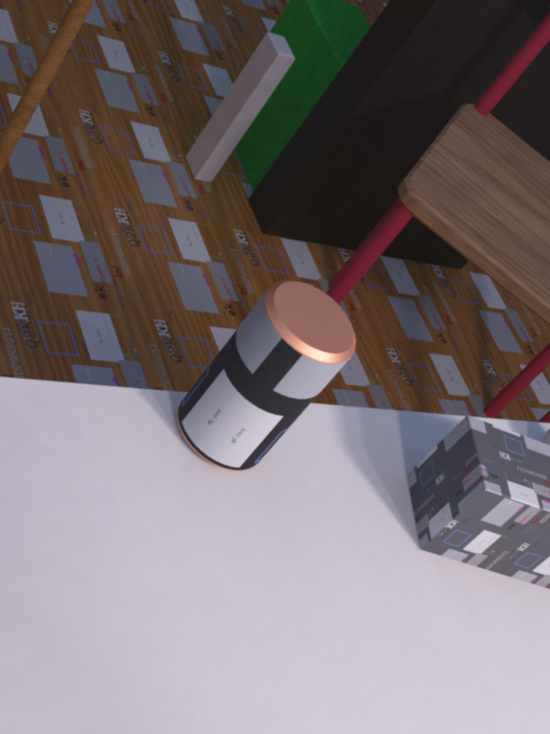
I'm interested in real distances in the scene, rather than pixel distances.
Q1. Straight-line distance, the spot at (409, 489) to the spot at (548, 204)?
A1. 125.7 centimeters

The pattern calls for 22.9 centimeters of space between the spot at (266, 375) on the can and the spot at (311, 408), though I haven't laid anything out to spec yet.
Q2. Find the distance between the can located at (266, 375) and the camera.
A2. 78.9 centimeters

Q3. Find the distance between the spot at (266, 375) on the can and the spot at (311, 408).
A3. 15.5 centimeters

